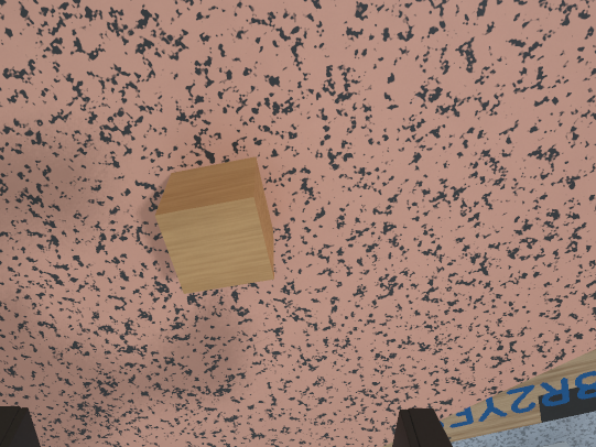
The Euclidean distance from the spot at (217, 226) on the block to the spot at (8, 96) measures 10.3 centimetres.
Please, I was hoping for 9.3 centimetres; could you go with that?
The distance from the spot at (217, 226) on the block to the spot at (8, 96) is 10.3 centimetres.
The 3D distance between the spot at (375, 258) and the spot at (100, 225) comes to 13.3 centimetres.
